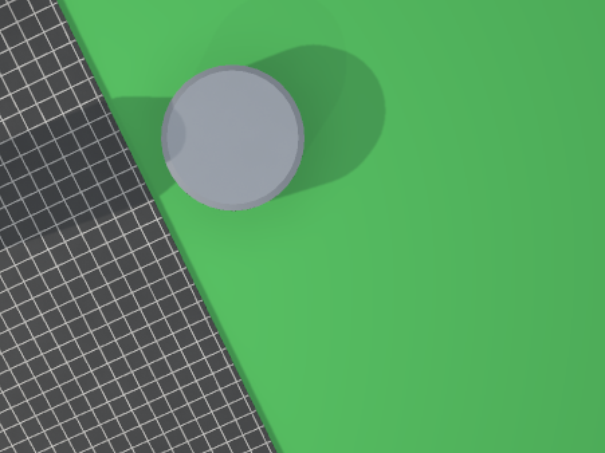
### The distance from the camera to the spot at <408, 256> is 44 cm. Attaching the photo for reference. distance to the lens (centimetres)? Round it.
44

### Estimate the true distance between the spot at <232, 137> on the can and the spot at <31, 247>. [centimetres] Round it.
18

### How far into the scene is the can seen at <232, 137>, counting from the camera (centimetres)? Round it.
38

